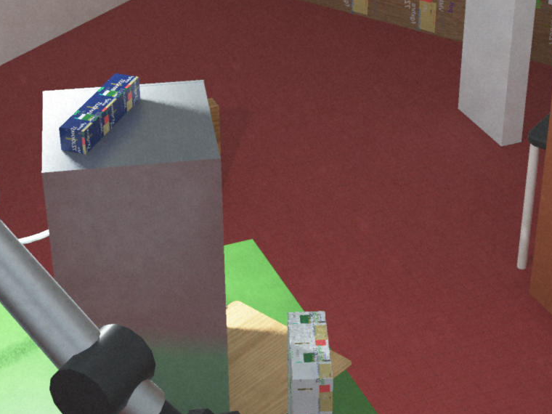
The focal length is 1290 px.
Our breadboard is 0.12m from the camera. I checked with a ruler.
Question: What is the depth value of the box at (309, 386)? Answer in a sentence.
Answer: The box at (309, 386) is at a depth of 1.91m.

